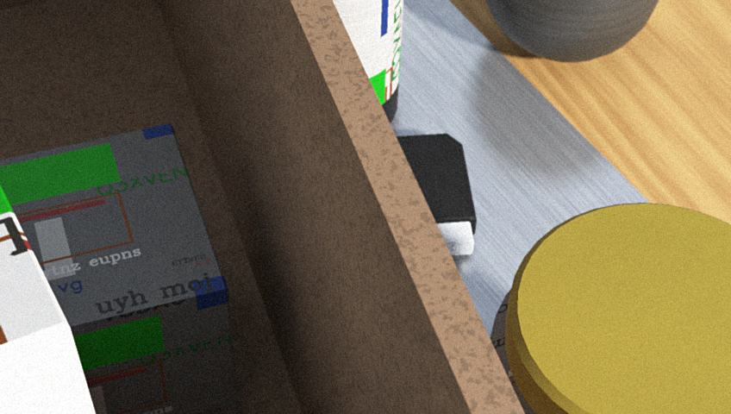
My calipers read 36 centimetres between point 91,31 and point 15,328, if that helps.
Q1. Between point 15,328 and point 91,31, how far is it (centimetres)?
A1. 36 centimeters.

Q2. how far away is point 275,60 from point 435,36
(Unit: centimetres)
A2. Approximately 24.4 centimeters.

